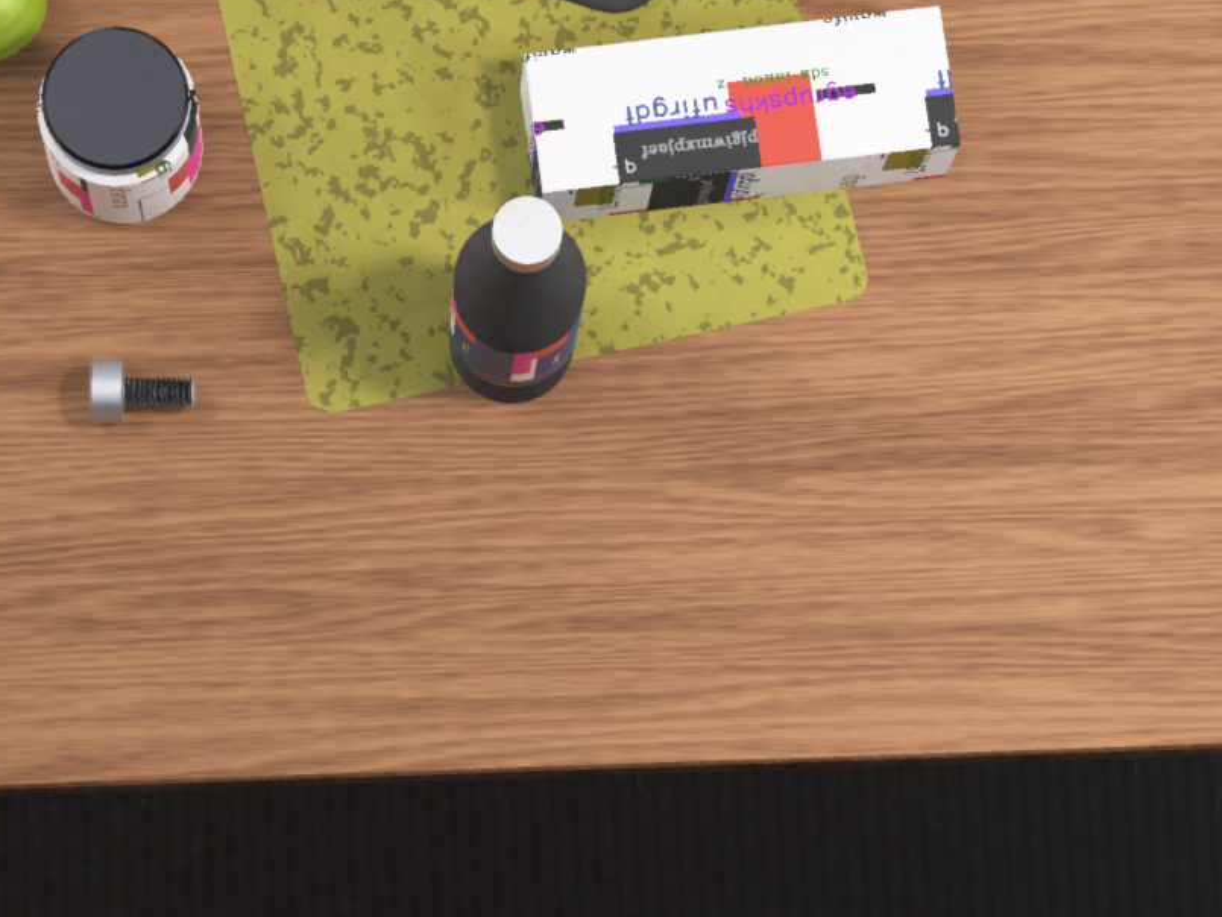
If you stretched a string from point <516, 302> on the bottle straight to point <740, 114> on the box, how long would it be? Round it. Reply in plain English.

The distance is about 0.2 metres.

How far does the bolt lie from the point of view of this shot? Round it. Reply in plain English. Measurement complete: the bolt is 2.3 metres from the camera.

2.3 metres from the camera.

